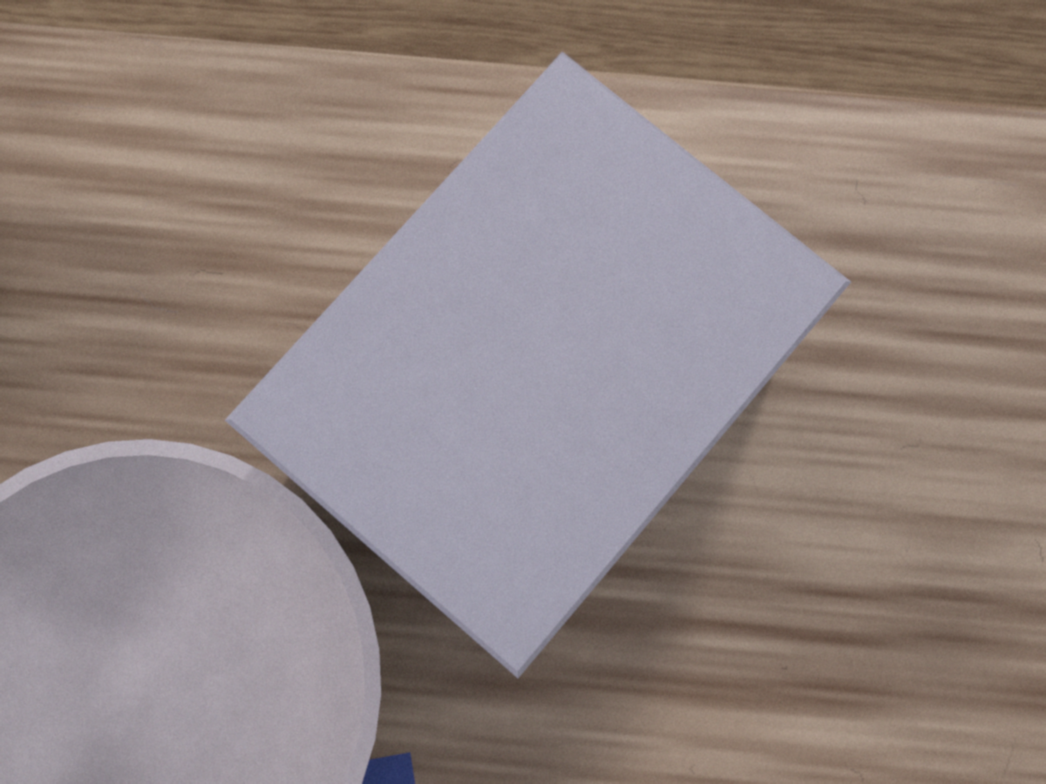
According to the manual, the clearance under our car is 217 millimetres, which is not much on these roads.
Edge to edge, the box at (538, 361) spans 86 millimetres.
